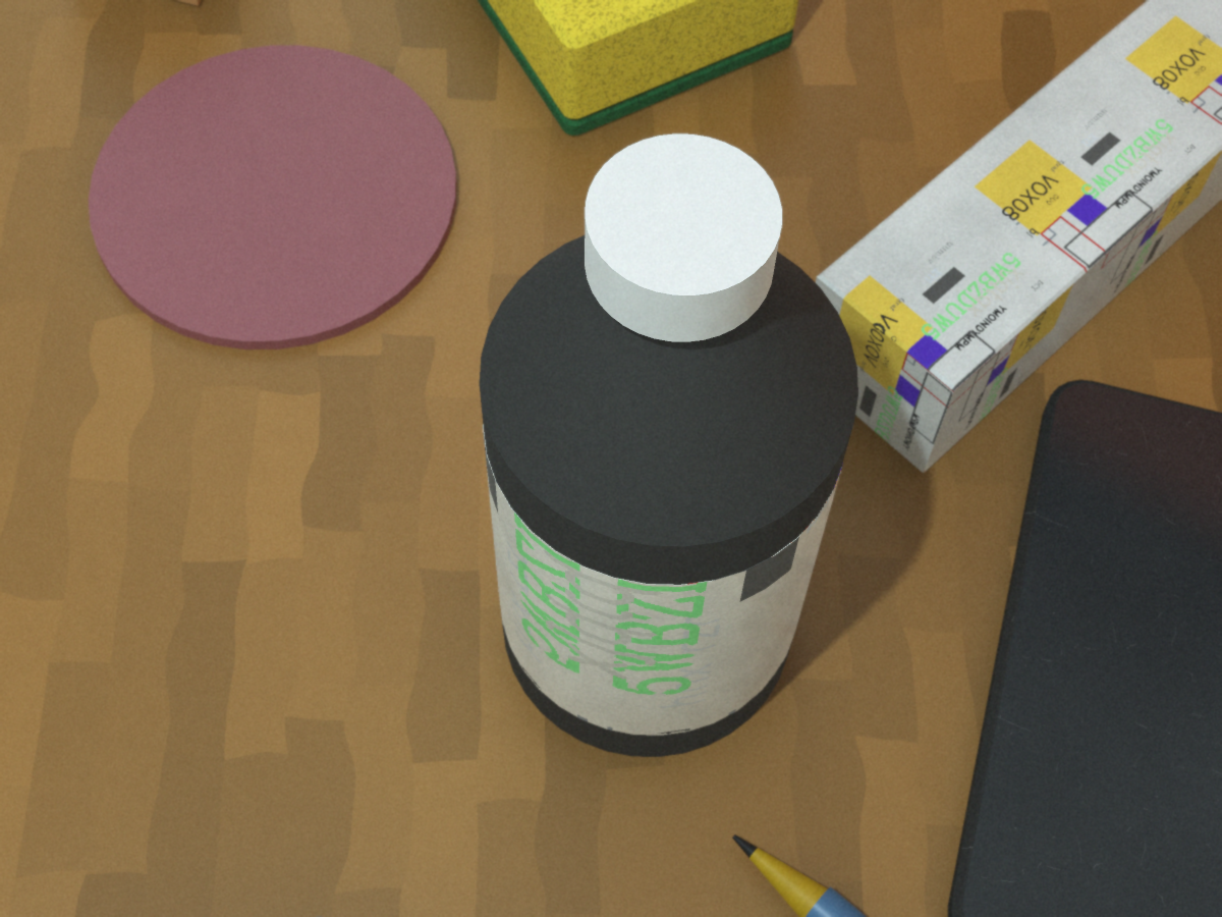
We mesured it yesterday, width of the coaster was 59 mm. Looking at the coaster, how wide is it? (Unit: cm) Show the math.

True size ≈ 5.9 cm (your figure)
There's nothing to calculate: the width is 5.9 cm.
